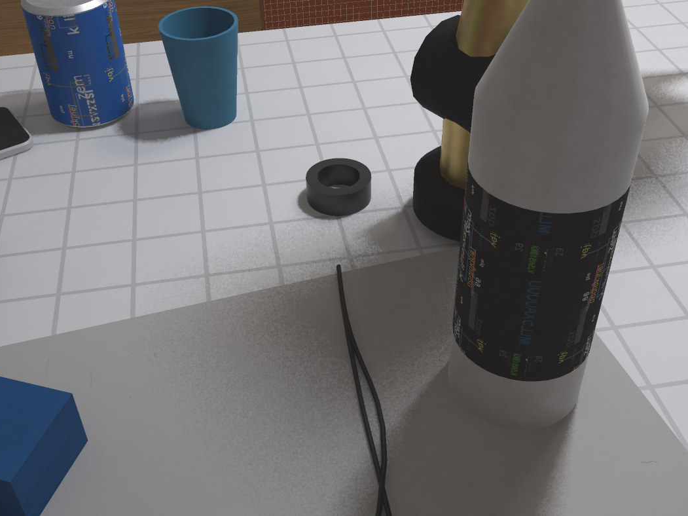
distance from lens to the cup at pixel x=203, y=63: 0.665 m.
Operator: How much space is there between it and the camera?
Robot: 0.665 m
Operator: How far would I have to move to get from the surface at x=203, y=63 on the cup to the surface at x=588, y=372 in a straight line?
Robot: 0.377 m
